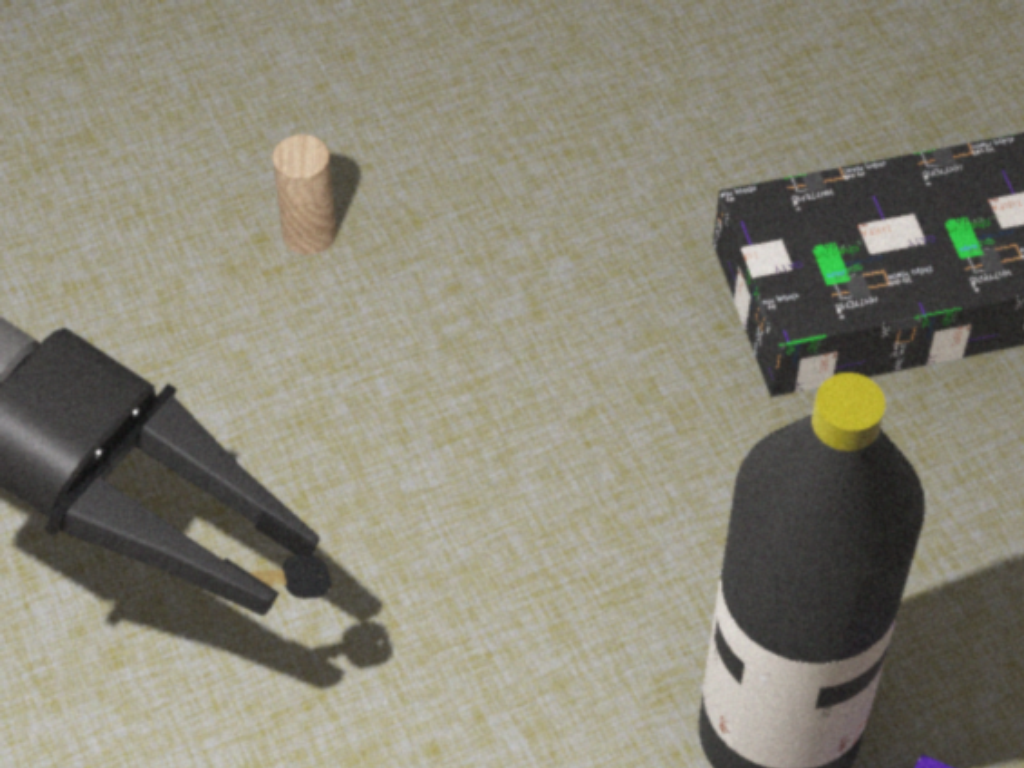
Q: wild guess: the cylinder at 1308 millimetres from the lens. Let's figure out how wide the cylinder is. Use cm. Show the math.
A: Distance from the camera: about 140.6 cm
Edge pixels: (277, 198), (331, 192)
Span in pixels = sqrt((331 - 277)^2 + (198 - 192)^2) = 54 px
Focal length: about 2370 px
True span = distance from the camera * span in pixels / focal length = 140.6 * 54 / 2370 = 3.2 cm
